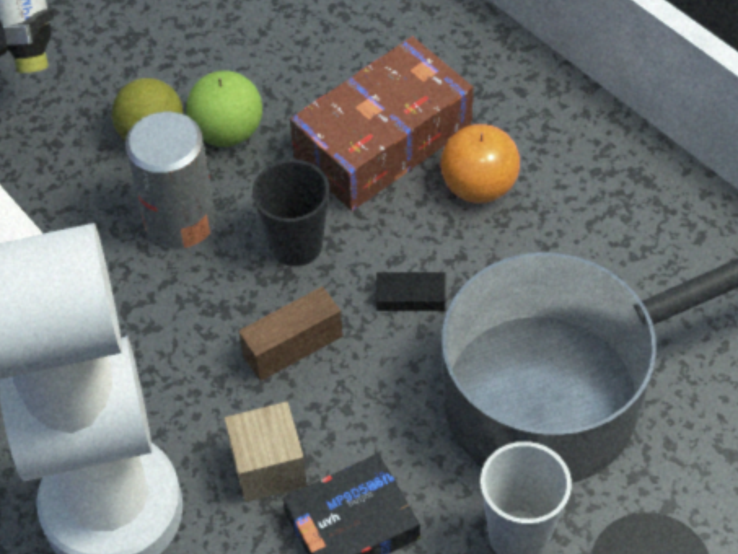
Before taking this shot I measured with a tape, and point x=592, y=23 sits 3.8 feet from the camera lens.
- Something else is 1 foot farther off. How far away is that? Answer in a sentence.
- It works out to 4.8 feet.
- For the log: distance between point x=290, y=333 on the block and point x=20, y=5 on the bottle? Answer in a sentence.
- Point x=290, y=333 on the block and point x=20, y=5 on the bottle are 1 foot apart.
